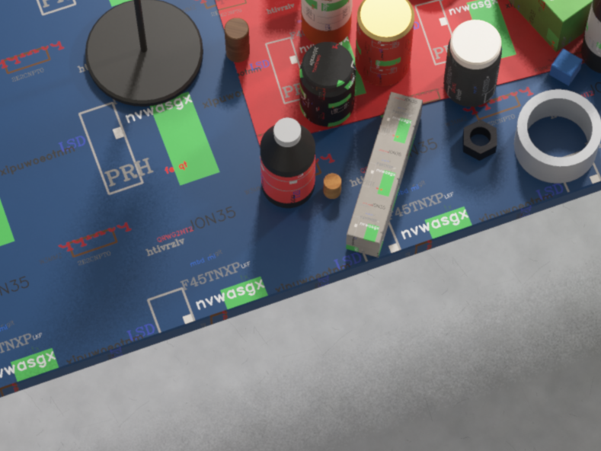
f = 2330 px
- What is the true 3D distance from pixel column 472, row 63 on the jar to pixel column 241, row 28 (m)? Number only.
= 0.28
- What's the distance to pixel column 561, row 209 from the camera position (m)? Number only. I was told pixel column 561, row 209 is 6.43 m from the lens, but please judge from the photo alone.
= 3.65
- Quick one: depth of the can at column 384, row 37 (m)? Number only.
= 2.66
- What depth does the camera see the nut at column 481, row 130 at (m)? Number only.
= 2.74
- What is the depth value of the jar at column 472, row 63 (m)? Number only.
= 2.66
